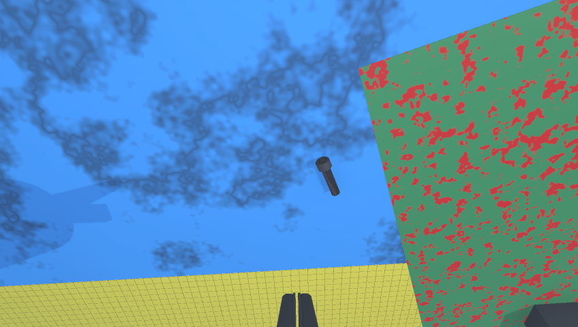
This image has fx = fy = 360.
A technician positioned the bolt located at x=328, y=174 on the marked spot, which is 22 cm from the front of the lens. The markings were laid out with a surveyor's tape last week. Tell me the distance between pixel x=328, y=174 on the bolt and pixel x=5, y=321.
~193.6 cm
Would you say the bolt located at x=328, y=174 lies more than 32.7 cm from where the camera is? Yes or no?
no
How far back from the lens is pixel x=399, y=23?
~17.9 cm
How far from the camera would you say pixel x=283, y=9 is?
~17.3 cm
